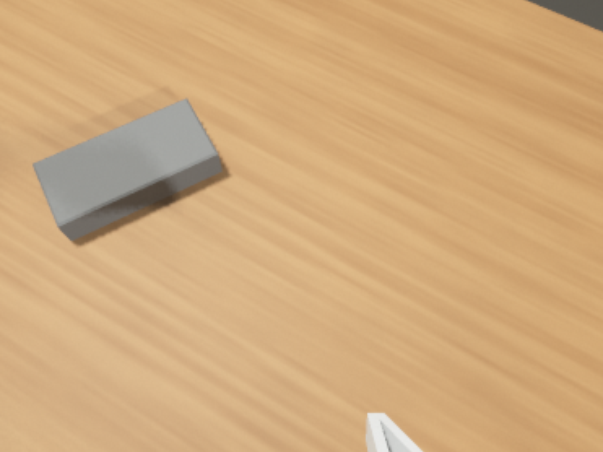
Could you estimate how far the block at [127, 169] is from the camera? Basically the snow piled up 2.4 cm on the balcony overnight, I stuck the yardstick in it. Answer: The range from the camera to the block at [127, 169] is 20.9 cm.
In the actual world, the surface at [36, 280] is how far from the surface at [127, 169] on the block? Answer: The distance from the surface at [127, 169] on the block to the surface at [36, 280] is 5.2 cm.
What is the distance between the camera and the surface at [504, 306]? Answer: The surface at [504, 306] is at a depth of 20.8 cm.
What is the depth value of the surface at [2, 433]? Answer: The camera is separated from the surface at [2, 433] by 18.8 cm.
